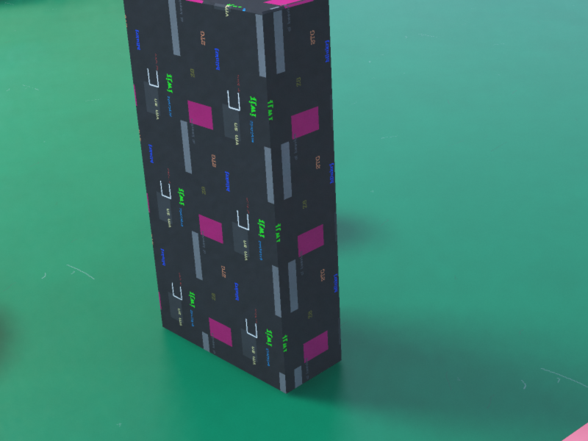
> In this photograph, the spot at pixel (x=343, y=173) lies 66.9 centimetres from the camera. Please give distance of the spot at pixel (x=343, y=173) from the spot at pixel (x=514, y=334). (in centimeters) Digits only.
22.3
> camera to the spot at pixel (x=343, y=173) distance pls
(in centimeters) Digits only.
66.9
